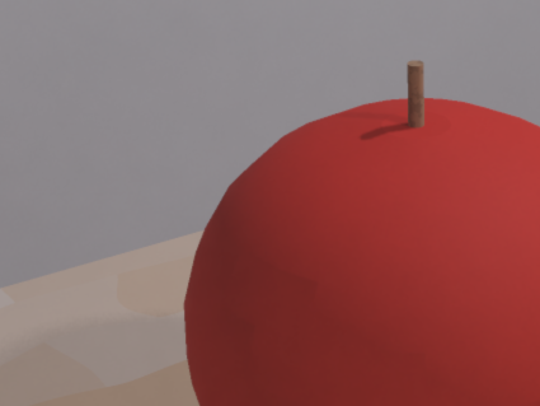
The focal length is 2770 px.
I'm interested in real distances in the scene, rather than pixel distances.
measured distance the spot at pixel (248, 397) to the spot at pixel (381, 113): 50 mm
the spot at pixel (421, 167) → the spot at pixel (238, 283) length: 33 mm
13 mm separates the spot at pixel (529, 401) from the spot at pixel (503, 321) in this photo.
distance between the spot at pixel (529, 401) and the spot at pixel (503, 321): 13 mm
